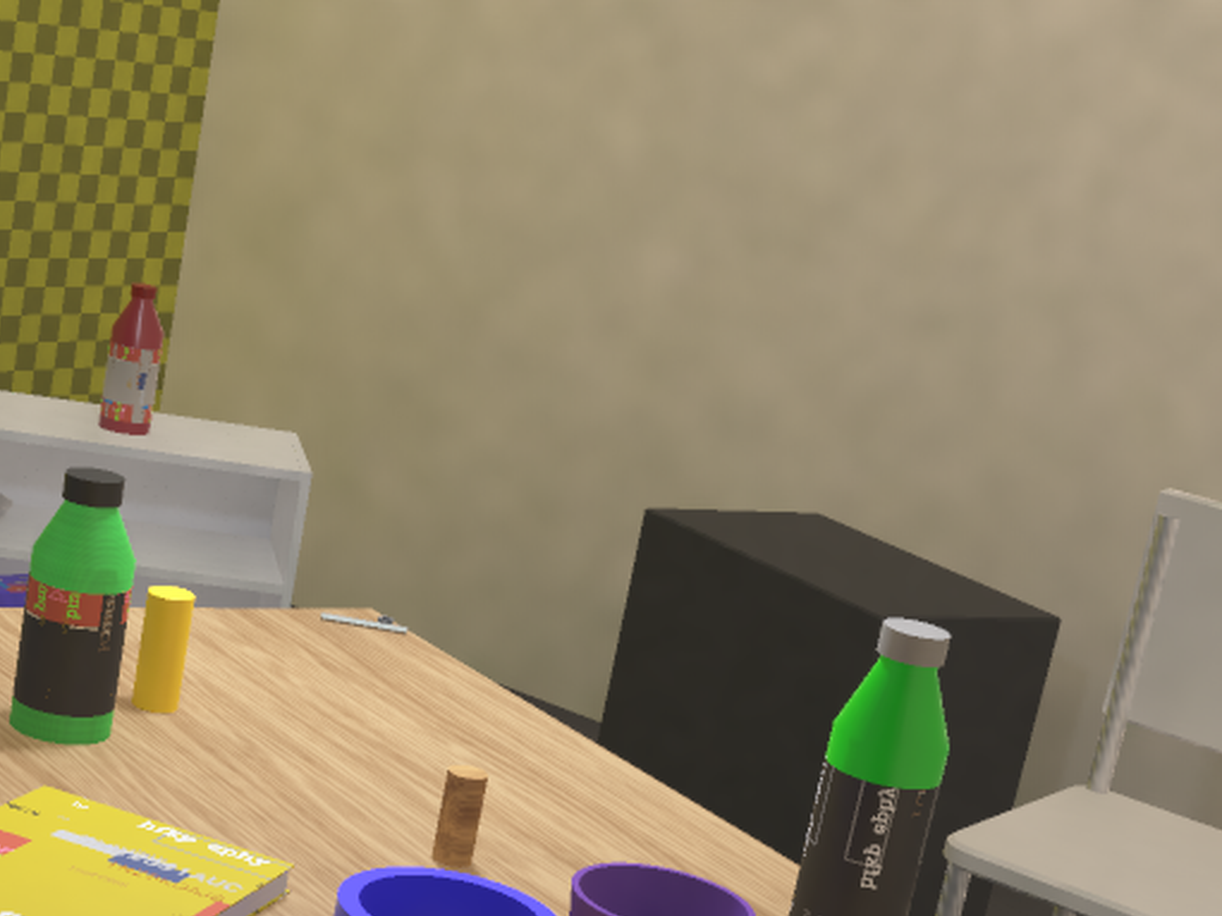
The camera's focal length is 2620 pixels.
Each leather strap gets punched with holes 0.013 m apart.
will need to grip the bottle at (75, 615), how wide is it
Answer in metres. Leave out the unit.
0.05
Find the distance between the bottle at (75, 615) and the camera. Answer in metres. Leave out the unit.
1.3
